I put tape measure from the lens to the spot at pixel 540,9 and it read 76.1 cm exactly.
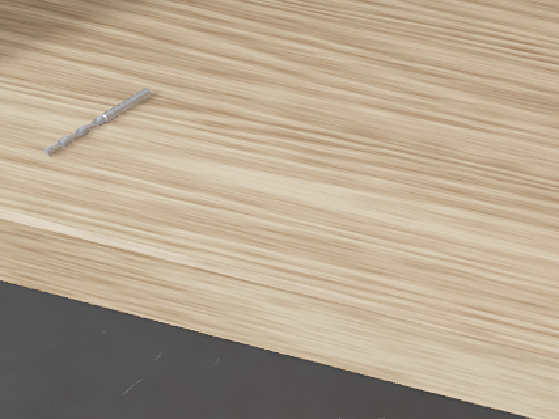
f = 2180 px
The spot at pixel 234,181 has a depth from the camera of 67 cm.
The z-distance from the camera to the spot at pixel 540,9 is 76.1 cm.
